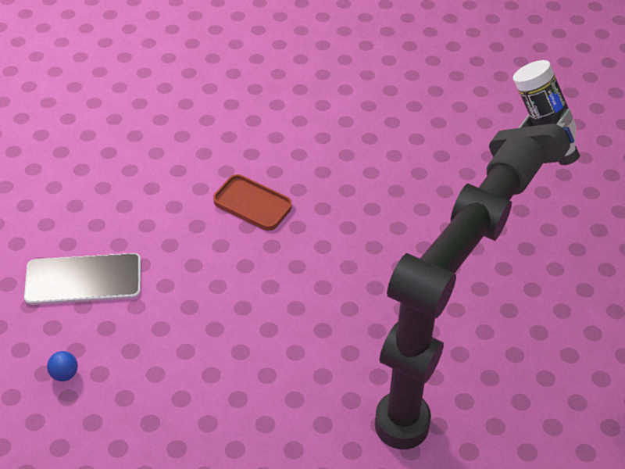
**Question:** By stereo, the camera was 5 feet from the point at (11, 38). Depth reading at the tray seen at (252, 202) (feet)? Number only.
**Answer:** 4

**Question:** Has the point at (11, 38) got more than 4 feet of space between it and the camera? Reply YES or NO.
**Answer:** YES

